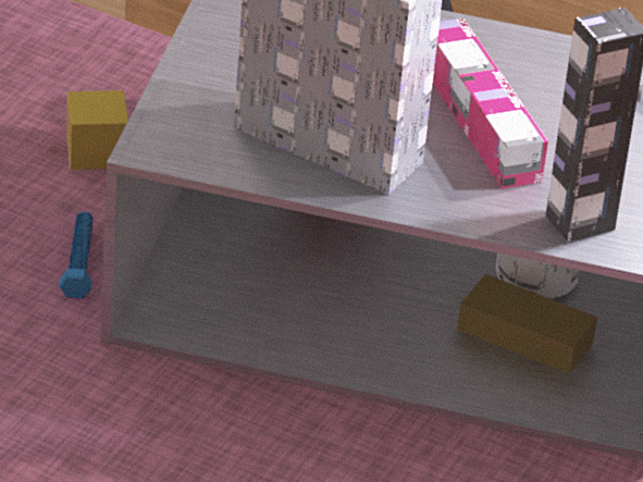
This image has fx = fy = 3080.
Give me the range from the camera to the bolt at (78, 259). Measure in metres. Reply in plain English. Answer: Roughly 2.71 m from the viewpoint.
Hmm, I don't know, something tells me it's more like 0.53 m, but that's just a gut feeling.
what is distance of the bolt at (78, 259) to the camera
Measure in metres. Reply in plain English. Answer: It's 2.71 m away.
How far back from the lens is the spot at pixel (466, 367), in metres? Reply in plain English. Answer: 2.65 m.
